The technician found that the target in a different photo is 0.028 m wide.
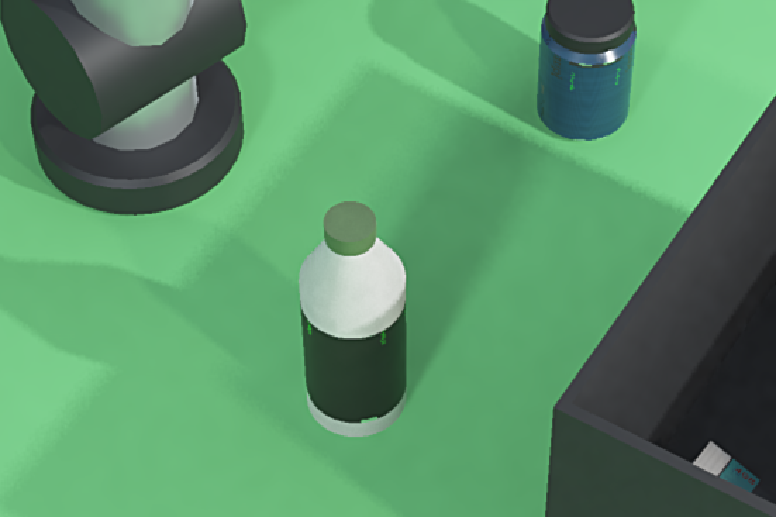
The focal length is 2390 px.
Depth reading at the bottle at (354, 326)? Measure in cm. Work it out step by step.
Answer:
True size ≈ 6.0 cm
Endpoints: (302, 319), (405, 318)
Apparent size = sqrt((405 - 302)^2 + (319 - 318)^2) = 103 px
Distance from the camera = focal length * true size / apparent size = 2390 * 6.0 / 103 = 139.2 cm
